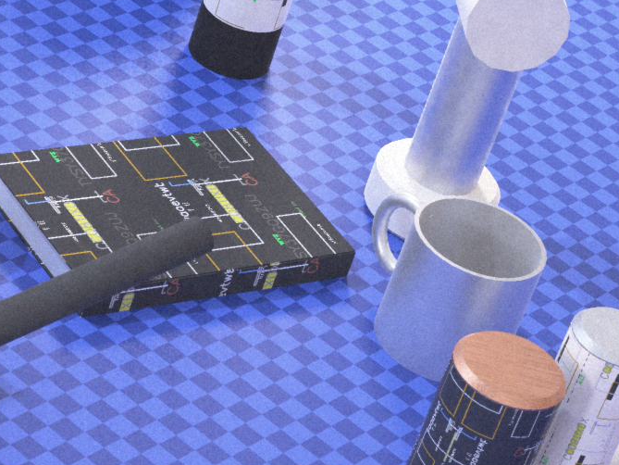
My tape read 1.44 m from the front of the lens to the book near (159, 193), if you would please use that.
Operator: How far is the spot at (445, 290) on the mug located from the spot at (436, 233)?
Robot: 0.06 m
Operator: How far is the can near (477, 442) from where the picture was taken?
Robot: 1.24 m
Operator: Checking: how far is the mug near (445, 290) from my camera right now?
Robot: 1.37 m
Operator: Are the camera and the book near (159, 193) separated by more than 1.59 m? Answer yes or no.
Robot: no
